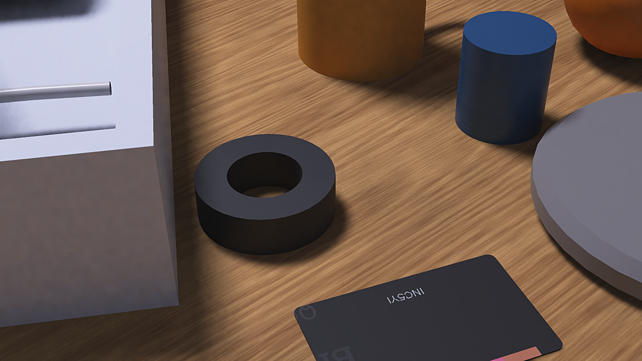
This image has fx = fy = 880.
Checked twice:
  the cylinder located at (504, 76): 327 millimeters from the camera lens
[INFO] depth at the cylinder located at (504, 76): 327 millimeters
